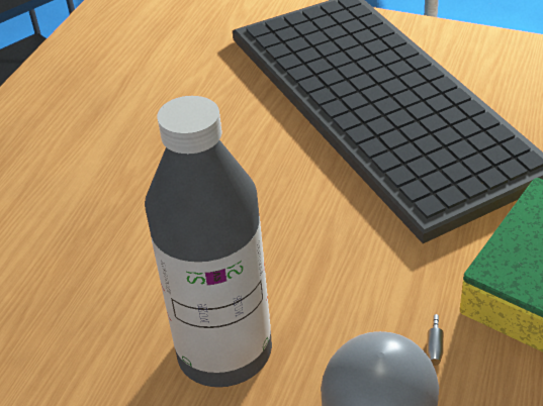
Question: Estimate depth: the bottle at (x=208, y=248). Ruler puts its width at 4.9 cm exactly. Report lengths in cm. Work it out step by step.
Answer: Physical span = 4.9 cm (given)
Edges: (153, 251), (260, 230)
Span in the image = sqrt((260 - 153)^2 + (251 - 230)^2) = 109 px
Focal length: about 920 px
Distance from the camera = focal length * physical span / span in the image = 920 * 4.9 / 109 = 41.4 cm
